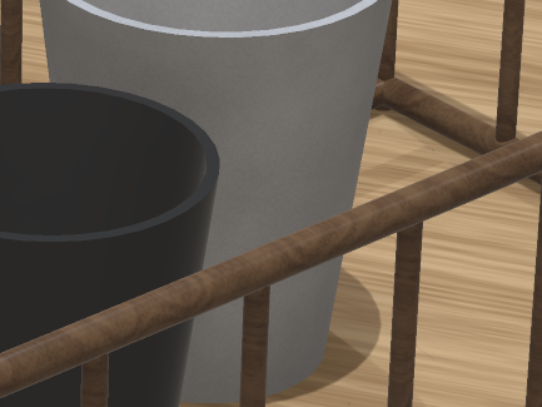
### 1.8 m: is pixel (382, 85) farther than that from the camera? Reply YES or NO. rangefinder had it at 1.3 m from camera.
NO.

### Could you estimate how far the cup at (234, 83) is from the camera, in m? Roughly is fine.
About 1.1 m.

